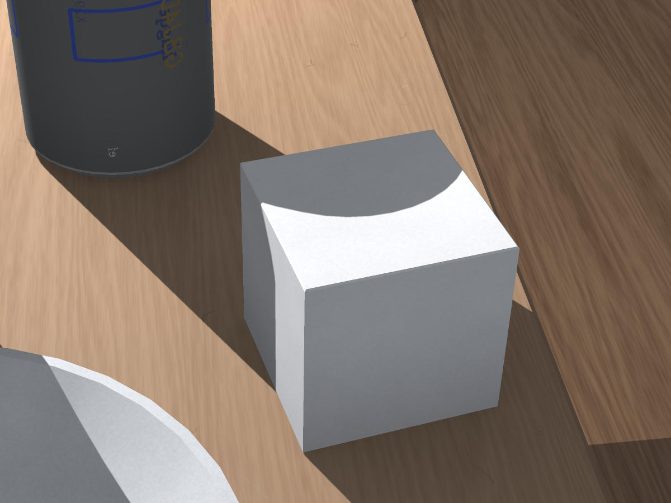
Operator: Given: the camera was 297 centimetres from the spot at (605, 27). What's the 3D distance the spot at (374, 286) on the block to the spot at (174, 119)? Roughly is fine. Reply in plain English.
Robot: Measured point to point, the spot at (374, 286) on the block and the spot at (174, 119) are 17 centimetres apart.
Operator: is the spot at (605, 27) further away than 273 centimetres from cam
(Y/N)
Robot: Y.
